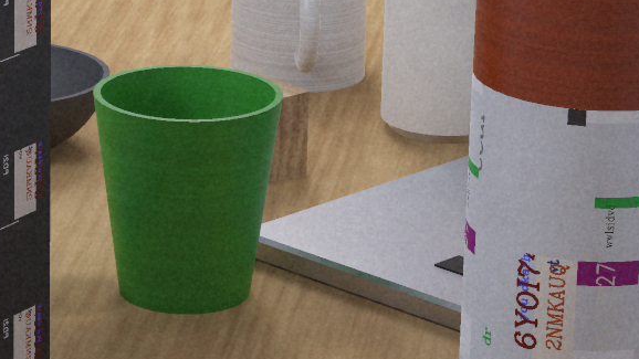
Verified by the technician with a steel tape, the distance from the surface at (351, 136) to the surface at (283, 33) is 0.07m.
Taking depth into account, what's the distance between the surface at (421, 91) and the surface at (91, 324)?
0.24m

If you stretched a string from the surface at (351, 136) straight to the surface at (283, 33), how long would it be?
It comes to 0.07m.

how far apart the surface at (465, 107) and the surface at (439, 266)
I get 0.17m.

